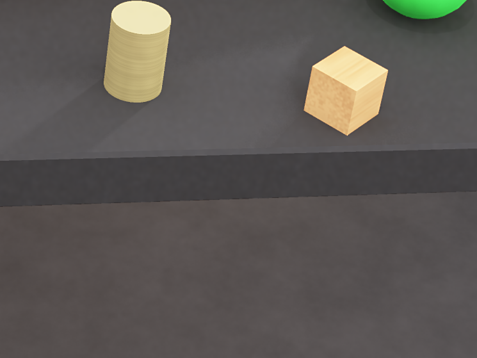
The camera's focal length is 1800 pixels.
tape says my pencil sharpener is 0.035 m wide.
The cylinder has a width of 0.027 m.
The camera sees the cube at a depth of 0.827 m.
